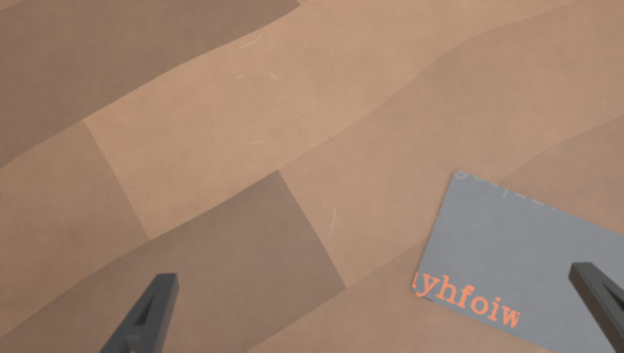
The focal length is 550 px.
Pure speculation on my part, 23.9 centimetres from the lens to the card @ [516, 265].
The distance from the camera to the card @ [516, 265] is 22 centimetres.
